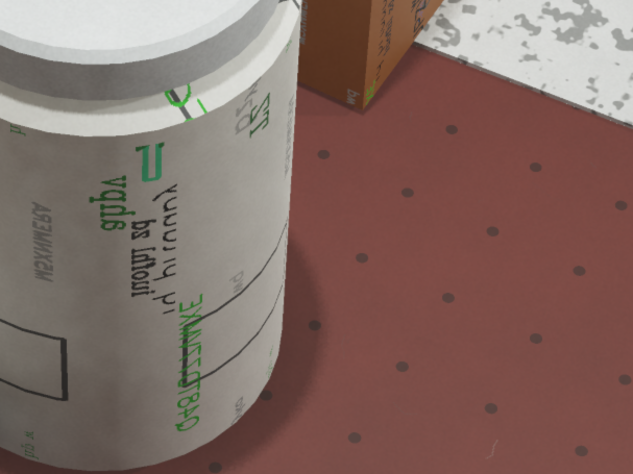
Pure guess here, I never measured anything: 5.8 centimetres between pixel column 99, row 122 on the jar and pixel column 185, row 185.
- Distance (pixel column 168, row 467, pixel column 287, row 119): 10.3 centimetres
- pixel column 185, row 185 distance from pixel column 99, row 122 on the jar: 2.9 centimetres
